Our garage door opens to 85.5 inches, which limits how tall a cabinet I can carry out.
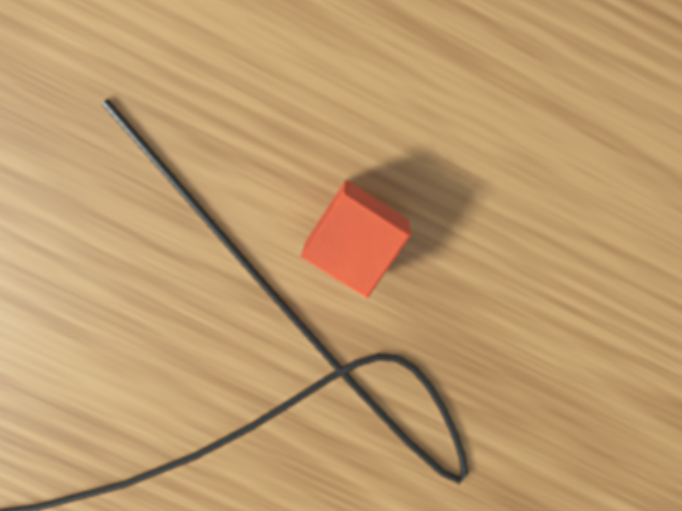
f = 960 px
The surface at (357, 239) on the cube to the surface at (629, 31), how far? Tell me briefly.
About 5.7 inches apart.

